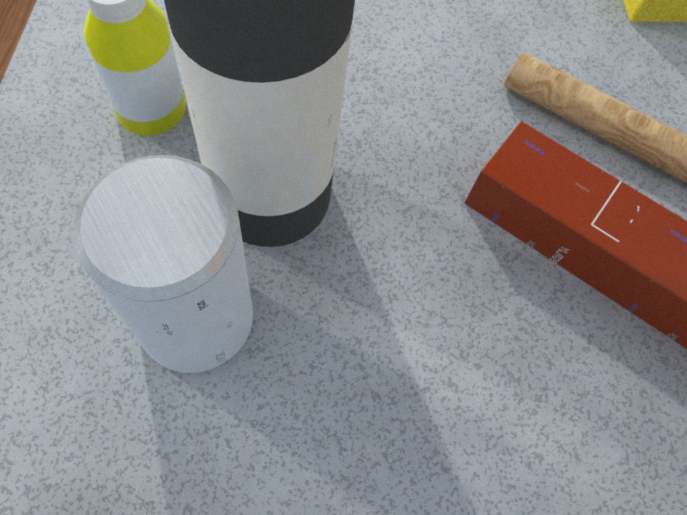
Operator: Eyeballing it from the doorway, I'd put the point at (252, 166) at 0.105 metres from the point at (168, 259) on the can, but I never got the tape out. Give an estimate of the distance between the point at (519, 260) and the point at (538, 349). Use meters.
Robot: I'd say 0.056 metres.
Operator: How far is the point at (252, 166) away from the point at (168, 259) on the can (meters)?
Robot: 0.077 metres
